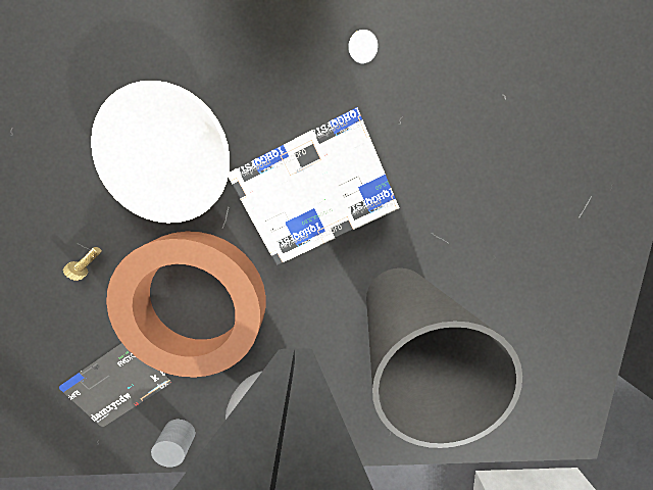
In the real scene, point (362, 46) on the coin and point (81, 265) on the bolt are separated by 25.8 centimeters, point to point.
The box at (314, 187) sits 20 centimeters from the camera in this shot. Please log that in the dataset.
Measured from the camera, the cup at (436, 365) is 20.7 centimeters away.
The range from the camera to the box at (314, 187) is 20 centimeters.
